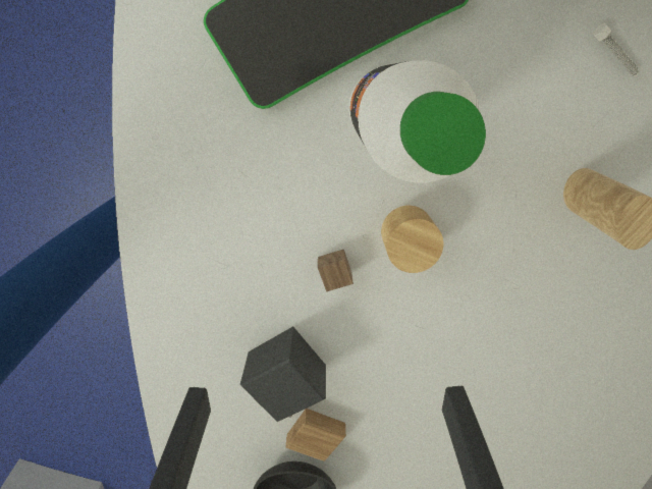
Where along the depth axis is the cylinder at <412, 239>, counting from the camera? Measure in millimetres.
Estimated at 273 mm.
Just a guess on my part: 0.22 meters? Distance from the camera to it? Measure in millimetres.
Roughly 273 mm from the viewpoint.
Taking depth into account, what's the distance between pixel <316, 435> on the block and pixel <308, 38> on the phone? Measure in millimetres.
Around 304 mm, point to point.
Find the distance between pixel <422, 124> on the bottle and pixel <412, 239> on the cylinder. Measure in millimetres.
About 132 mm apart.
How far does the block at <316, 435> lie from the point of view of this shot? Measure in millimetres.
I'd say 349 mm.
